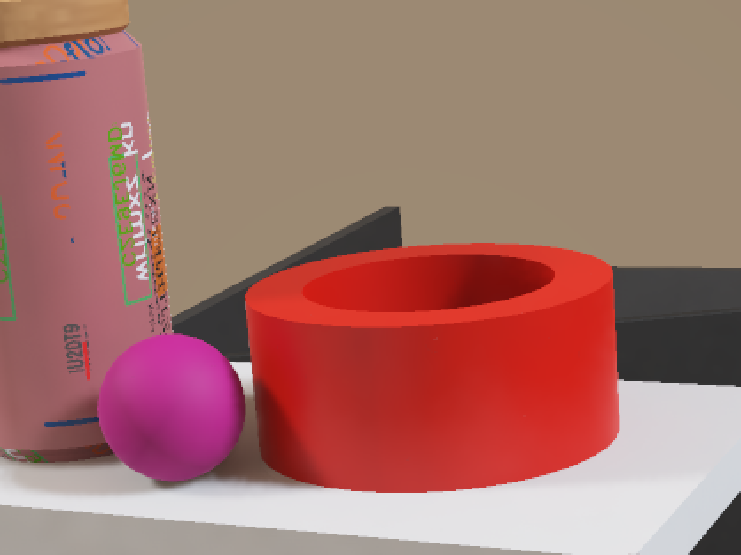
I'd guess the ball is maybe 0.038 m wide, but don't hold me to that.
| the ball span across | 0.041 m. |
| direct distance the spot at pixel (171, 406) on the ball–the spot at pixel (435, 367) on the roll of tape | 0.076 m. |
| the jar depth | 0.577 m. |
